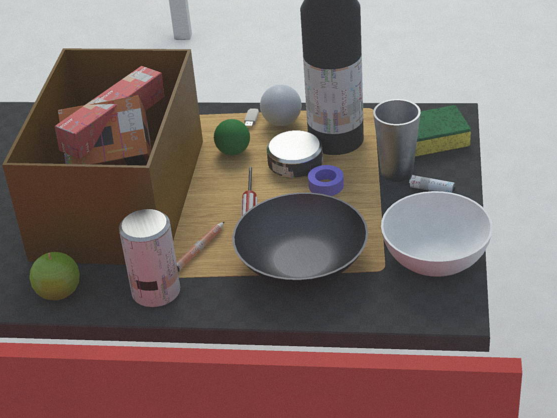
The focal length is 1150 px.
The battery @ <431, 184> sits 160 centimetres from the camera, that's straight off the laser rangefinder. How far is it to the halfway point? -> 80 centimetres
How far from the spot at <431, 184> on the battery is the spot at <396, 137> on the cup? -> 8 centimetres
